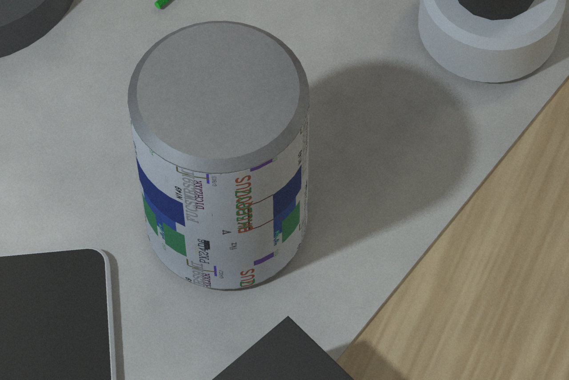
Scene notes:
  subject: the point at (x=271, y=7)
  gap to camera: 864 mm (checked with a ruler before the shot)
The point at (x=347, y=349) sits 769 mm from the camera.
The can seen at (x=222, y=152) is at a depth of 685 mm.
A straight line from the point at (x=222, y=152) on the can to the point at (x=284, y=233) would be 82 mm long.
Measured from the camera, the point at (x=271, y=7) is 864 mm away.
